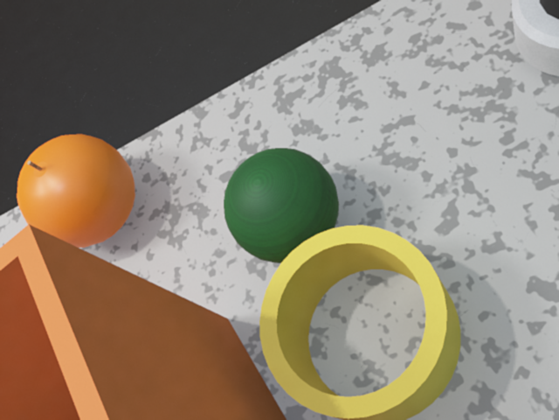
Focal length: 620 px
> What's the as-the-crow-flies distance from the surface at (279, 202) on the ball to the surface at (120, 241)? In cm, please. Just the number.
16.2
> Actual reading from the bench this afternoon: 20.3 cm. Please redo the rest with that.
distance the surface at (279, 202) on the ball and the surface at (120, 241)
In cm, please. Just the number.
20.3
